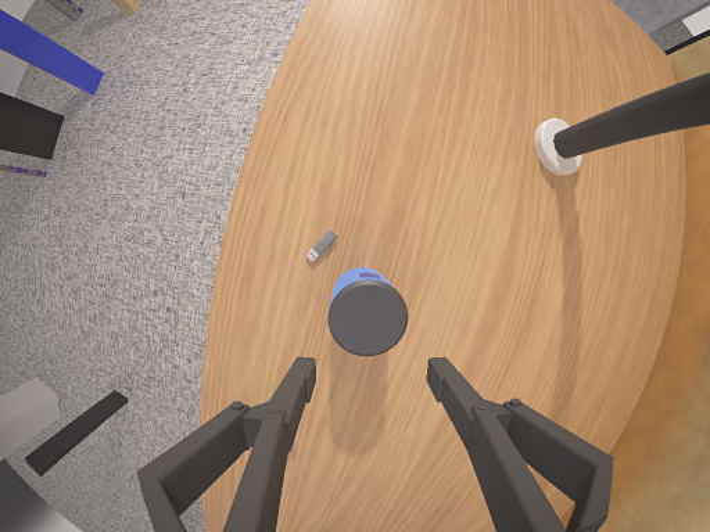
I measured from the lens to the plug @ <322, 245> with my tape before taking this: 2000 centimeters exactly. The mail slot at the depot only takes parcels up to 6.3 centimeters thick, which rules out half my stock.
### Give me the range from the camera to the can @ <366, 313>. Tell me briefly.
Roughly 25.7 centimeters from the viewpoint.

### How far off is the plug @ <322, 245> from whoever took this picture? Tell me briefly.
2000 centimeters can't be right. It looks like about 35 centimeters.

